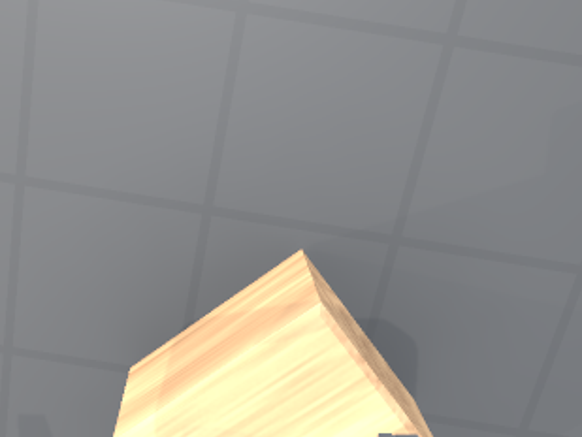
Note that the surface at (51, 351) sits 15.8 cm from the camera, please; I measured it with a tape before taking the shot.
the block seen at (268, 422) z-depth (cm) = 13
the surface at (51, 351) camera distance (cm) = 15.8
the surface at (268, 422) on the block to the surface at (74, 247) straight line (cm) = 5.7
